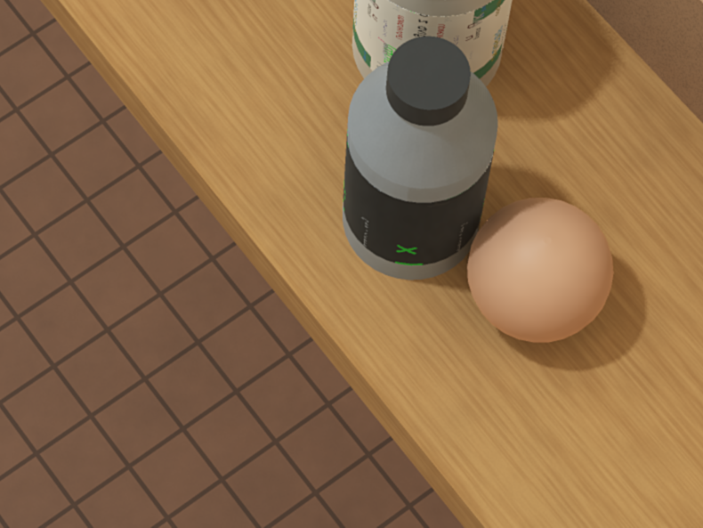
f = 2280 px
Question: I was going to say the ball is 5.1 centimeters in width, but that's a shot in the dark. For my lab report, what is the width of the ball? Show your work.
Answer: Depth ≈ 87.9 cm
Edges: (469, 255), (610, 284)
Span in pixels = √((610 - 469)² + (284 - 255)²) = 144 px
Physical span = depth × span in pixels / focal length = 87.9 × 144 / 2280 = 5.6 cm
